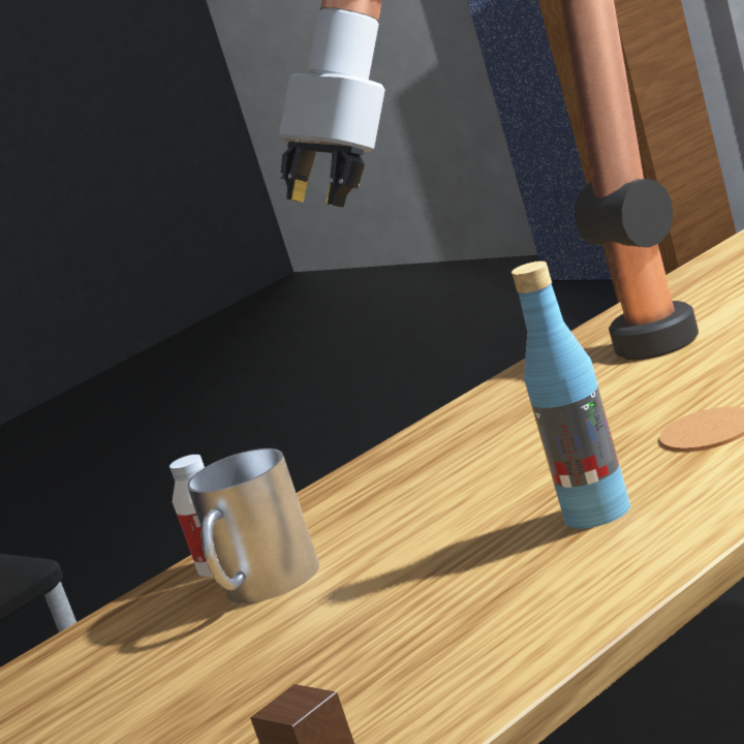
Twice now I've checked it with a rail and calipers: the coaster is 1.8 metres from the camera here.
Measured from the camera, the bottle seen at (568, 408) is 1.6 metres away.
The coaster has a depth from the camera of 1.8 metres.
